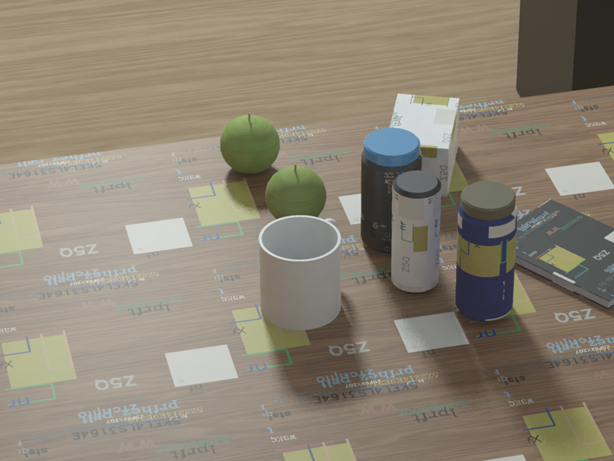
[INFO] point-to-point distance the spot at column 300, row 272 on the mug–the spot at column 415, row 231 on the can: 0.14 m
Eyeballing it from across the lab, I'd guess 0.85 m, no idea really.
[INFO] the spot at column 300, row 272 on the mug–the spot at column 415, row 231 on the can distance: 0.14 m
